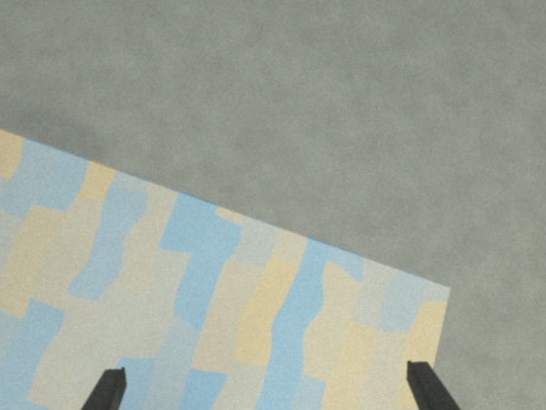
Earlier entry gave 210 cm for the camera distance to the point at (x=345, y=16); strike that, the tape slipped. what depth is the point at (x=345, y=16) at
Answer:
134.8 cm
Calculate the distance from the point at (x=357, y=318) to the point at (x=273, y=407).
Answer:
7 cm
